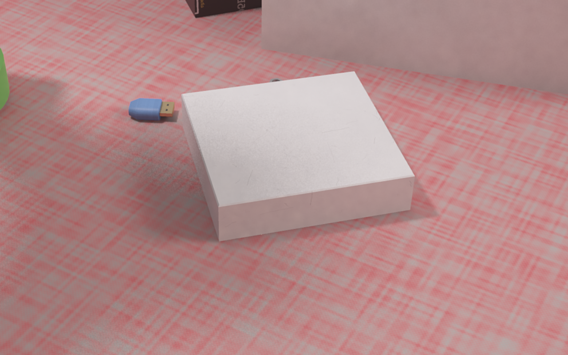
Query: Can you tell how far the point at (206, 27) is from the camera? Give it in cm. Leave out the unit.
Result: 80.3
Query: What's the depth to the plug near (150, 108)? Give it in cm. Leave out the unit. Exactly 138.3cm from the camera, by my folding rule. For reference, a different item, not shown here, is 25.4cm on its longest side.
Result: 138.3
